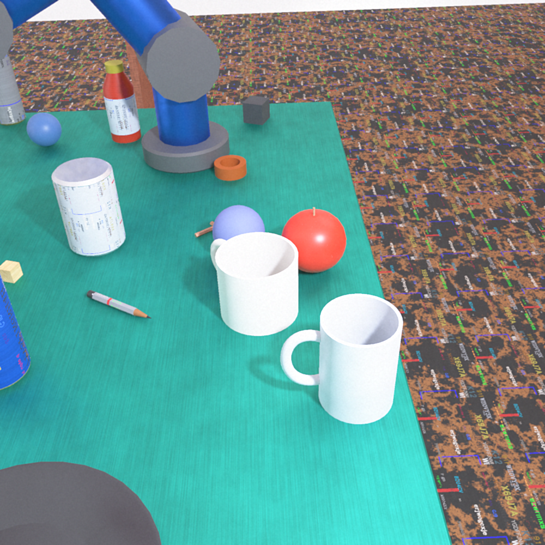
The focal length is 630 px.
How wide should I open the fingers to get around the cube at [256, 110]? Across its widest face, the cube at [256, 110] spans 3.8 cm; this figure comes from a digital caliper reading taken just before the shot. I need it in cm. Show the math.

Physical span = 3.8 cm (from the question)
Answer: 3.8 cm
